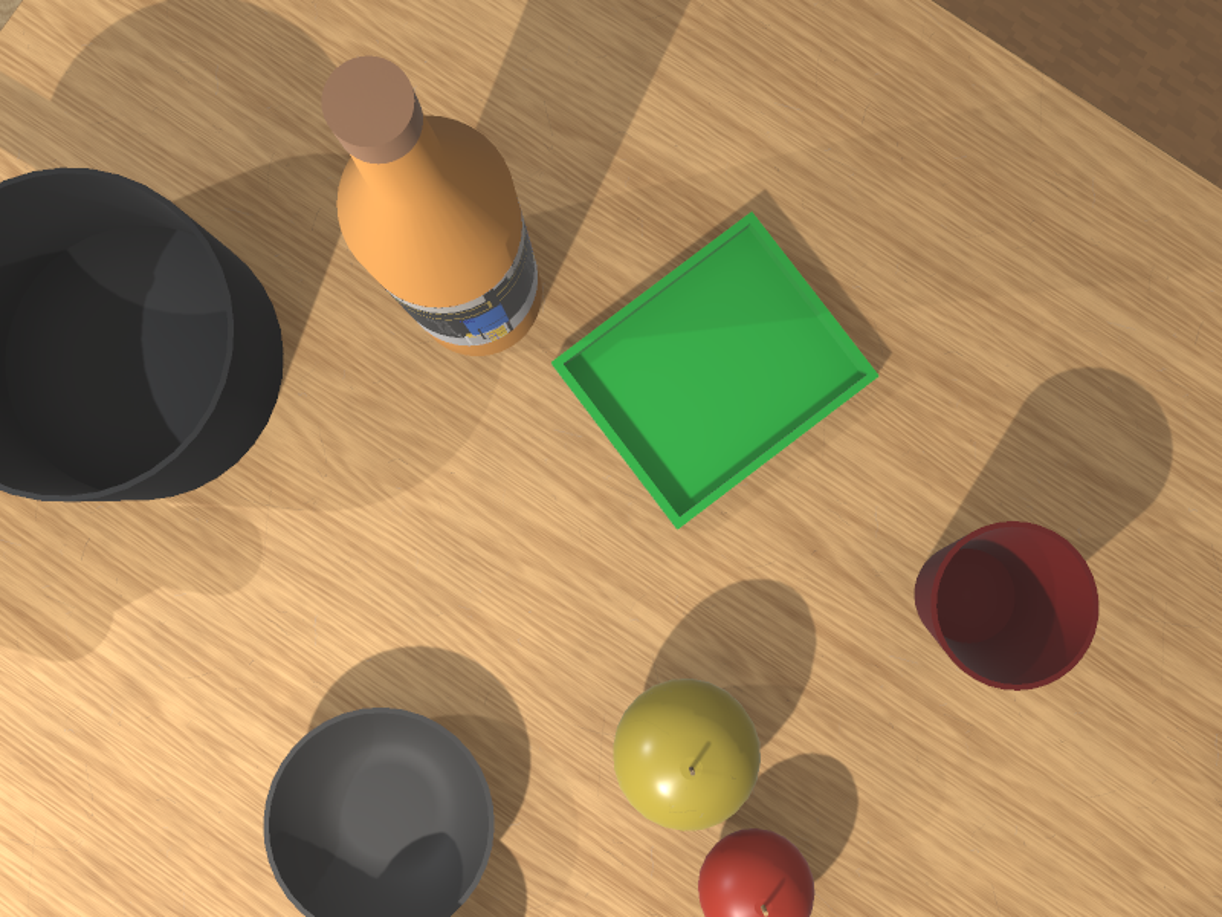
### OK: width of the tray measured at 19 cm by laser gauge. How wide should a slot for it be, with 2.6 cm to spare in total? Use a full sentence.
That comes to 21.6 cm.

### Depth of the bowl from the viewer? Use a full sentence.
The depth of the bowl is 83.7 cm.

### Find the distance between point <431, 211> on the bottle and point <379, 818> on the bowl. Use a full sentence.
Taking depth into account, point <431, 211> on the bottle and point <379, 818> on the bowl are 48.7 cm apart.

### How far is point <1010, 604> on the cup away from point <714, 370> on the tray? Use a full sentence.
A string stretched from point <1010, 604> on the cup to point <714, 370> on the tray would measure 28.6 cm.

